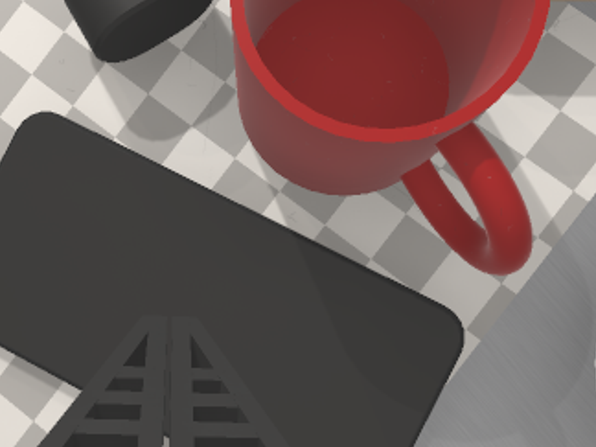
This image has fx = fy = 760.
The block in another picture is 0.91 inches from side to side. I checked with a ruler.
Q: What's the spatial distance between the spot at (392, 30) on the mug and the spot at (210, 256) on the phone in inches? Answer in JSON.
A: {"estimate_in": 3.6}
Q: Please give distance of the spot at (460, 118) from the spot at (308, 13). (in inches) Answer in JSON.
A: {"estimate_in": 3.7}
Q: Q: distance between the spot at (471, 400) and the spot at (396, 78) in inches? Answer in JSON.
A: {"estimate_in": 4.1}
